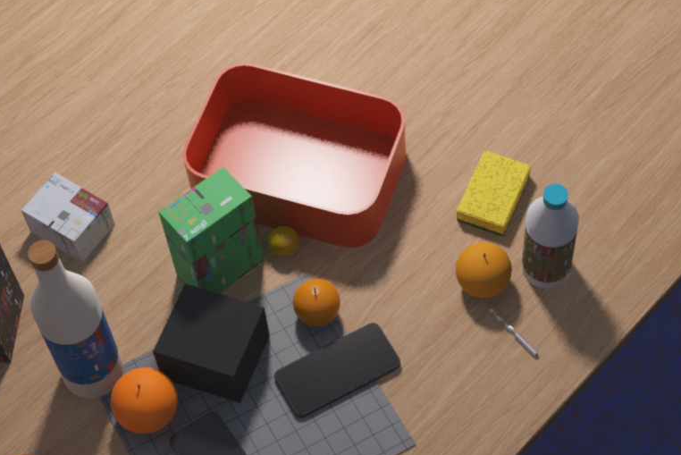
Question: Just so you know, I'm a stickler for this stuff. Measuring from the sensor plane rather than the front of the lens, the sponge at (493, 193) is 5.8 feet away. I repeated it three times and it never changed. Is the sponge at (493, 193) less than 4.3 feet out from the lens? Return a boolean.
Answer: false

